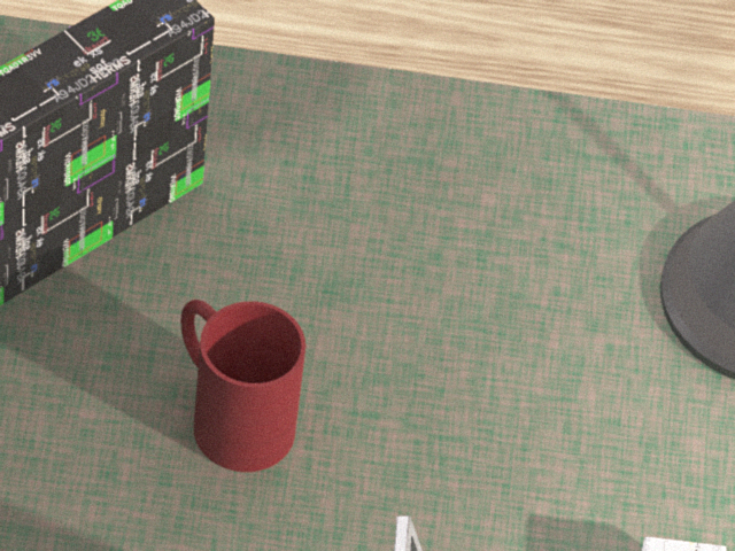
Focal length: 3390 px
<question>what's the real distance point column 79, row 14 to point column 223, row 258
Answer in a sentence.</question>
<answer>Taking depth into account, point column 79, row 14 and point column 223, row 258 are 134 centimeters apart.</answer>
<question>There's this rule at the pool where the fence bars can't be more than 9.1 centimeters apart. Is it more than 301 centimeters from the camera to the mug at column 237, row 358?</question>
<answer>No.</answer>
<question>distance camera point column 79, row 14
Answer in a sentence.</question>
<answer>Point column 79, row 14 is at a depth of 370 centimeters.</answer>
